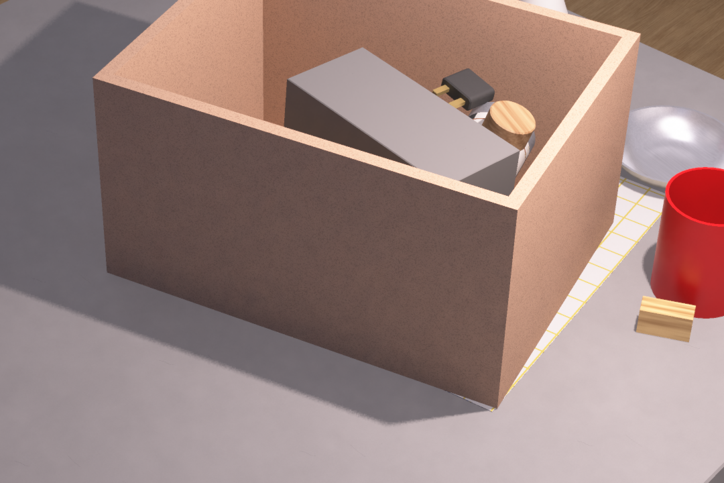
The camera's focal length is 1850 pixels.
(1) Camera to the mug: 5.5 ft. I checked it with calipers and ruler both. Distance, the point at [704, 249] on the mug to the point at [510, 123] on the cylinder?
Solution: Straight line: 0.7 ft.
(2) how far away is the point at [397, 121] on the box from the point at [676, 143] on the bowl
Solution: I get 1.4 ft.
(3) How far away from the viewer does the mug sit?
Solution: Depth: 5.5 ft.
